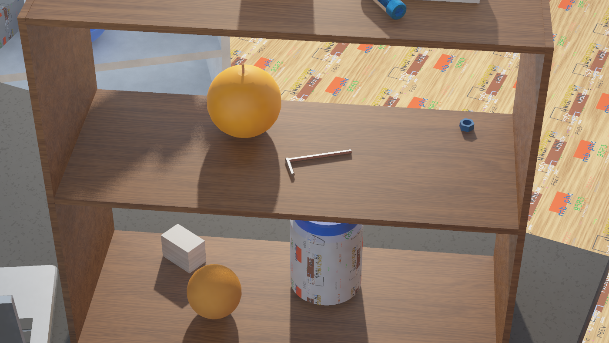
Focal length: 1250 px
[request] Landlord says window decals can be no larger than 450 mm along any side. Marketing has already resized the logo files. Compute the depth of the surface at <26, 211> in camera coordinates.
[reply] Looks like 1441 mm.
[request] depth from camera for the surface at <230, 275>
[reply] Maybe 1276 mm.
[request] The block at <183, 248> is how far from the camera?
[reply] 1338 mm, roughly.
